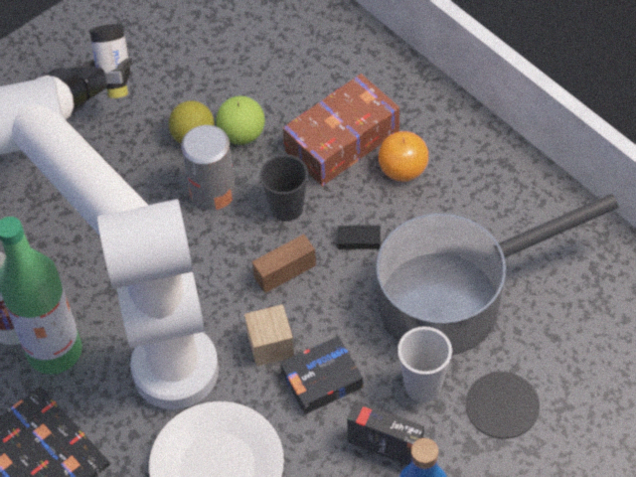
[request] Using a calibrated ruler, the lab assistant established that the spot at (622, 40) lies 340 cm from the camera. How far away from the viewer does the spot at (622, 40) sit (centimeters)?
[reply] 340 cm
